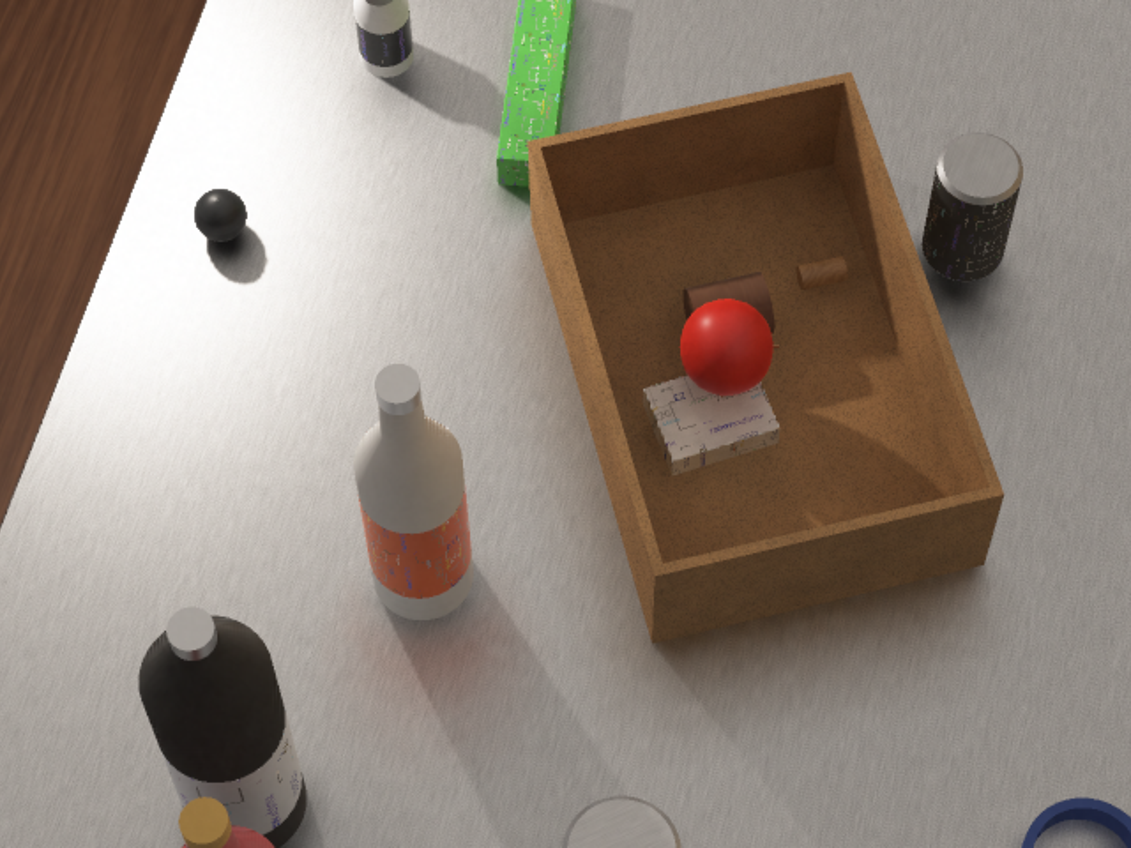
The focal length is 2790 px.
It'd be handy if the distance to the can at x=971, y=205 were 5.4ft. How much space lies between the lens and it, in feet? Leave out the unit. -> 7
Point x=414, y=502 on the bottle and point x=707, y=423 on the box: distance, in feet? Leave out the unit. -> 1
